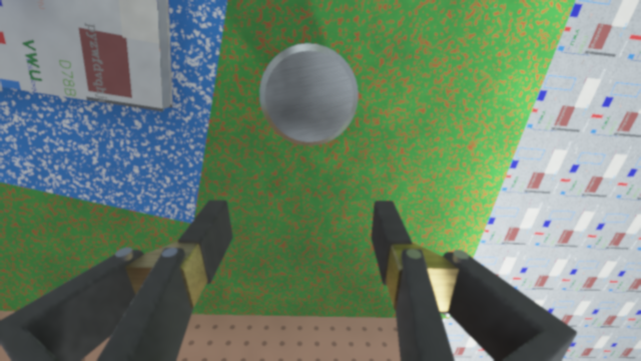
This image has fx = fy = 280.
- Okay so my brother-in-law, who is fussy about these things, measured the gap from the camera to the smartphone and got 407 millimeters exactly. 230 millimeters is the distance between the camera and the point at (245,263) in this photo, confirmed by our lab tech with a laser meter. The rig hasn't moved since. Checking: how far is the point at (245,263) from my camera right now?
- 230 millimeters
